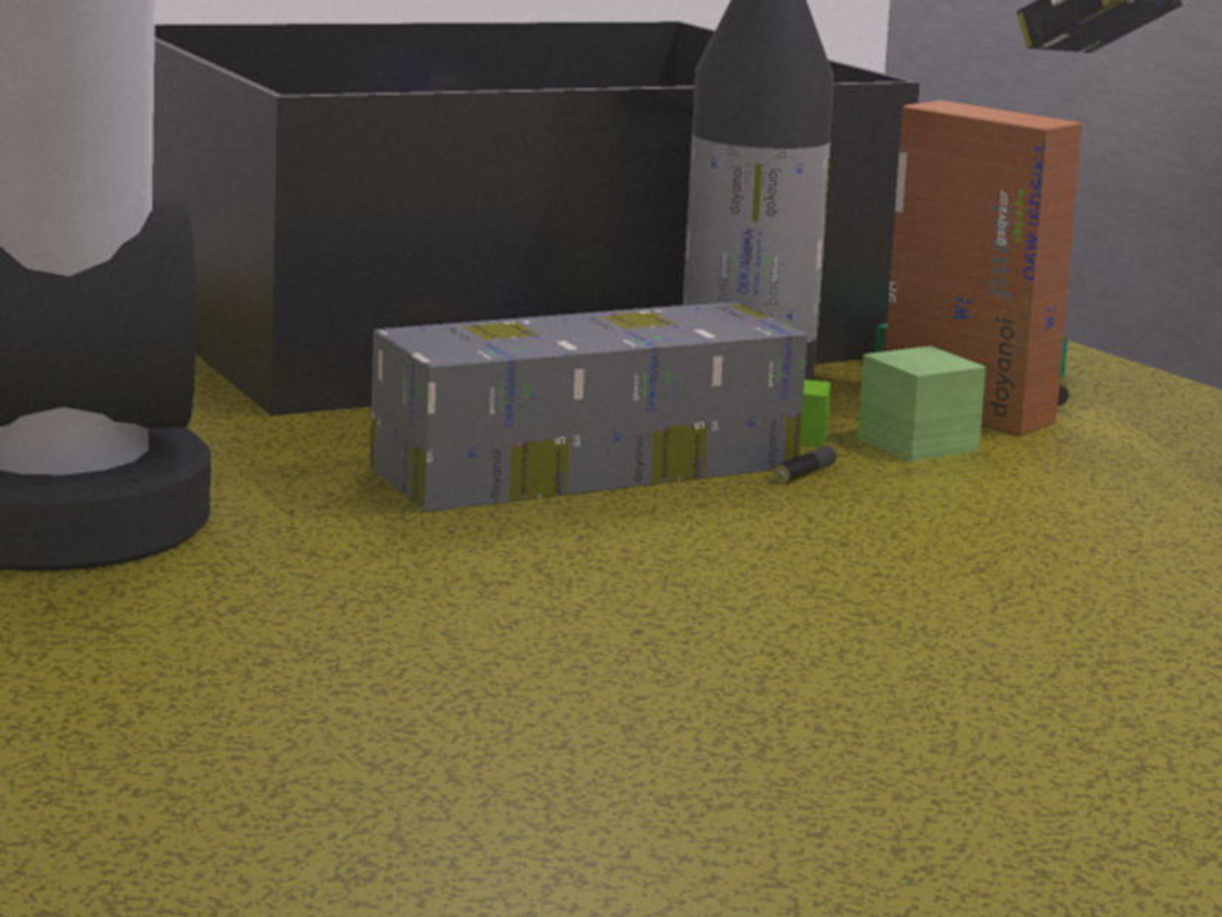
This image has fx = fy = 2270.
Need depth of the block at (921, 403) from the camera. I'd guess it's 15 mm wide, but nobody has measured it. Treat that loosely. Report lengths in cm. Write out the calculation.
Real span: about 6.5 cm
Edges: (860, 399), (982, 408)
Apparent span = sqrt((982 - 860)^2 + (408 - 399)^2) = 122 px
Depth = focal length * real span / apparent span = 2270 * 6.5 / 122 = 120.9 cm
